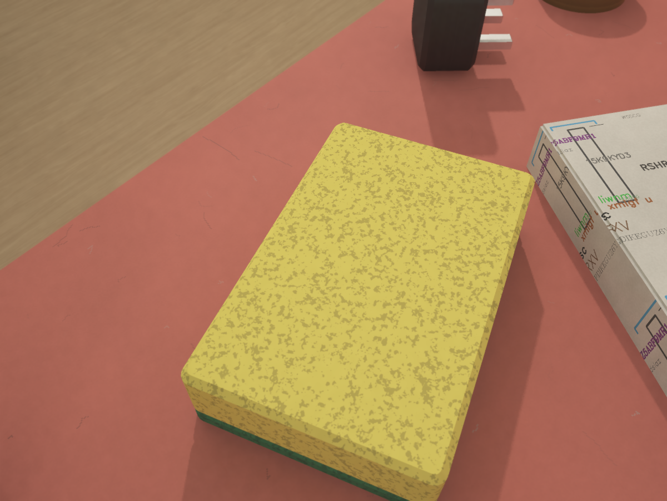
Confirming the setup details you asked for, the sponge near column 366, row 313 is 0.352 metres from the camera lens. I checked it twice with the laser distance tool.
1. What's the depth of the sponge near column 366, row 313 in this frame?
0.352 metres
